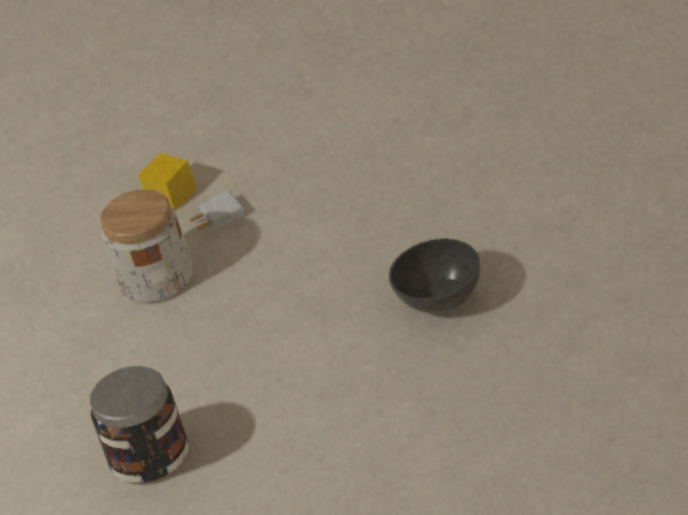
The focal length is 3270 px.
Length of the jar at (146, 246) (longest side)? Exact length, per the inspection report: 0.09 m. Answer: 0.09 m.
